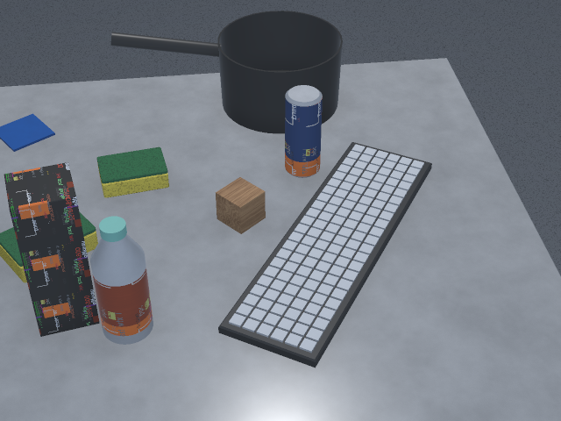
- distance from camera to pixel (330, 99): 1459 millimetres.
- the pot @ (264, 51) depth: 1570 millimetres.
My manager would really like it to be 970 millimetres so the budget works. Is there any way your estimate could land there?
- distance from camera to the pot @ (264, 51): 1570 millimetres.
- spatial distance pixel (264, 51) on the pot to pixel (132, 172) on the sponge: 381 millimetres.
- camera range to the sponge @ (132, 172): 1320 millimetres.
